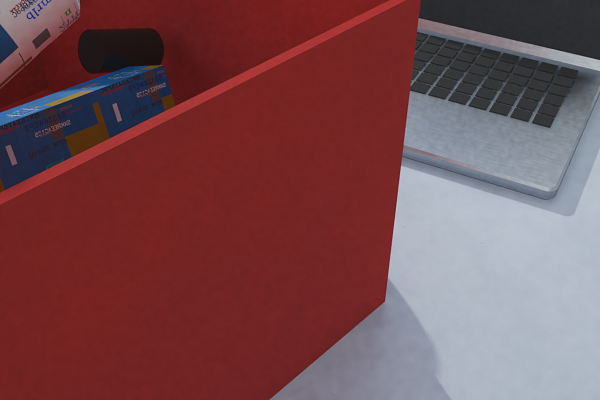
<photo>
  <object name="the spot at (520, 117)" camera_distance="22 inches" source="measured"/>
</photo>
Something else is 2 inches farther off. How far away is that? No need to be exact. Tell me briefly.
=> That comes to 24 inches.
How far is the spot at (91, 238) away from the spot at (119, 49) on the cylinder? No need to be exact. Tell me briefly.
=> 8 inches
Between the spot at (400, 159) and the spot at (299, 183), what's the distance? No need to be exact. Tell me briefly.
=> I get 3 inches.
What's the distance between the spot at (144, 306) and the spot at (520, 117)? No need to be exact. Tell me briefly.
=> It comes to 15 inches.
